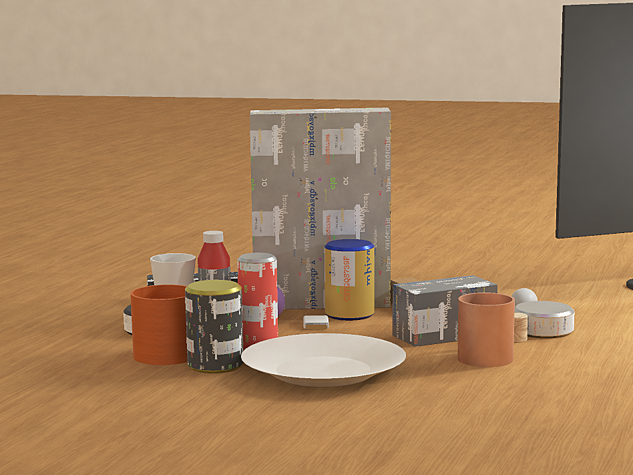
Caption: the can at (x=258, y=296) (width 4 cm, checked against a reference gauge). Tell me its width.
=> 4 cm.
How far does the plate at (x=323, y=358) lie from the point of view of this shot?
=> 157 cm.
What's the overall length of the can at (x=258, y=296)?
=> 10 cm.
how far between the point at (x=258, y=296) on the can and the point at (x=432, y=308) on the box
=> 21 cm.
